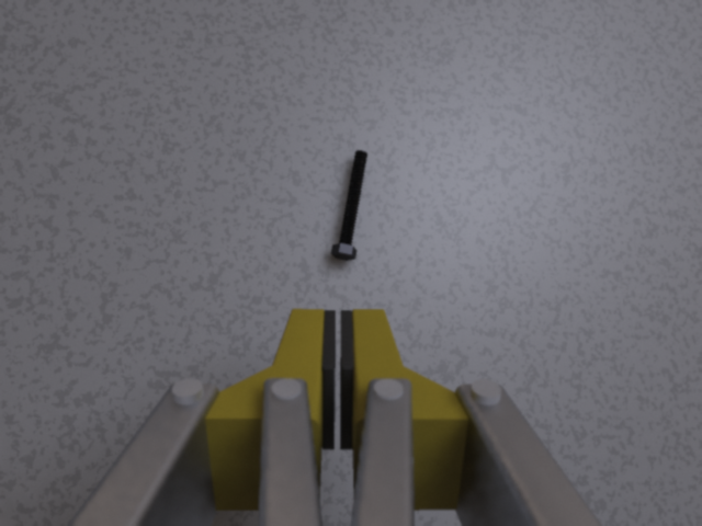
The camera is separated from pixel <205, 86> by 0.17 meters.
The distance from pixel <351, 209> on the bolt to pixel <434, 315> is 0.04 meters.
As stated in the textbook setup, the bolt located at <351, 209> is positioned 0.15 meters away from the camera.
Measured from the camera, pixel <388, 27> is 0.17 meters away.
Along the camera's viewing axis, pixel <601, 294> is 0.16 meters out.
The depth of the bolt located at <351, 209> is 0.15 meters.
